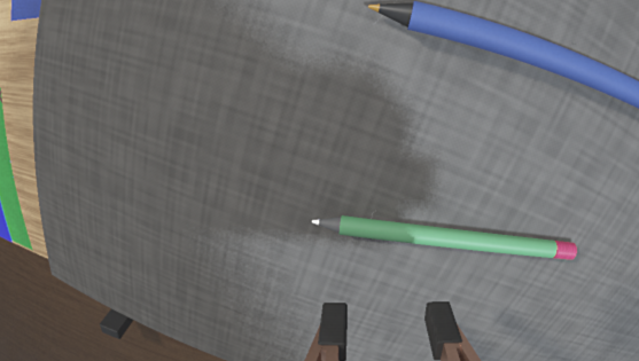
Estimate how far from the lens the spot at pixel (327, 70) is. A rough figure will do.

About 5 inches

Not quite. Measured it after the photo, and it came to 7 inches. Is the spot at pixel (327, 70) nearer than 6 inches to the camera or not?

No

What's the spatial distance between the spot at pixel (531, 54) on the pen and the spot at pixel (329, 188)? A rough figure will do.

About 5 inches

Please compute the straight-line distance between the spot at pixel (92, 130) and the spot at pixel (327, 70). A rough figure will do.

About 6 inches

